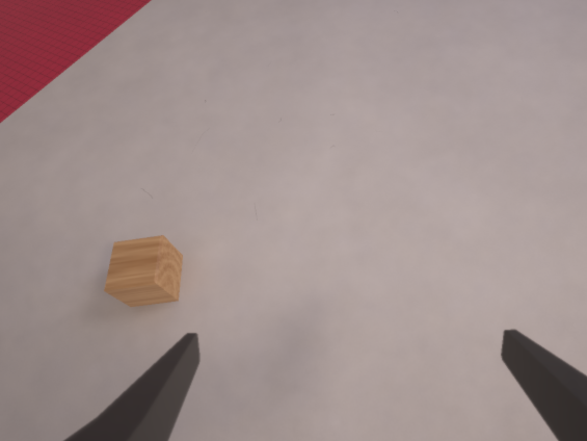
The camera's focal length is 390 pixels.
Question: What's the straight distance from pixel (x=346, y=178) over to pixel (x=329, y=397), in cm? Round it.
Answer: Roughly 14 cm.

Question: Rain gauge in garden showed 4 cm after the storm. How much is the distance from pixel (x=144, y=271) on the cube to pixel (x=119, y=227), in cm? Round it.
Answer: It comes to 8 cm.

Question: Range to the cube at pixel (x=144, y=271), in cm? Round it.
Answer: Close to 22 cm.

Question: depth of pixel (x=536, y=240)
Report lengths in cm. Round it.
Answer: The depth is 22 cm.

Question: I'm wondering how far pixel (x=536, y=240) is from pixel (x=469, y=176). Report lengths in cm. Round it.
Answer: Somewhere around 6 cm.

